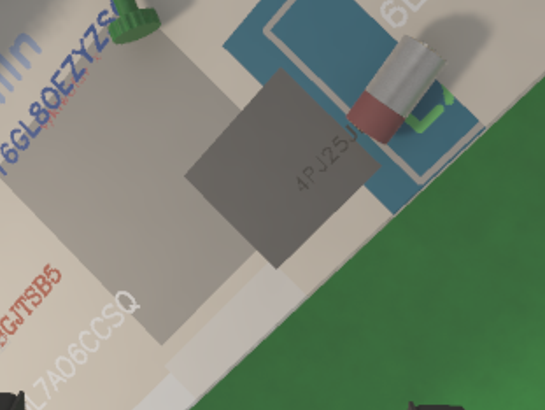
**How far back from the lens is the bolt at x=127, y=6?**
15.4 inches

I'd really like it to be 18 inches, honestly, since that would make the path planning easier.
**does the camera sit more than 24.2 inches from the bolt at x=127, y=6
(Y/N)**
N

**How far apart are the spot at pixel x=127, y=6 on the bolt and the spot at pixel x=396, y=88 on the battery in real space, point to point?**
6.1 inches

